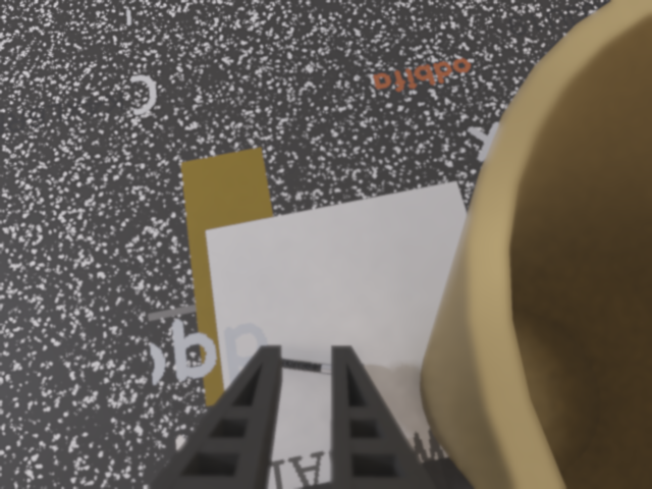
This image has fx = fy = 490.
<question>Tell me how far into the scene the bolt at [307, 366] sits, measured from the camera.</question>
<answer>13.3 cm</answer>
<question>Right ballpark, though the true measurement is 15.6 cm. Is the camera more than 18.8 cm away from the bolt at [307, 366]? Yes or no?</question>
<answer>no</answer>
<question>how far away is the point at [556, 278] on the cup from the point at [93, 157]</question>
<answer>17 cm</answer>
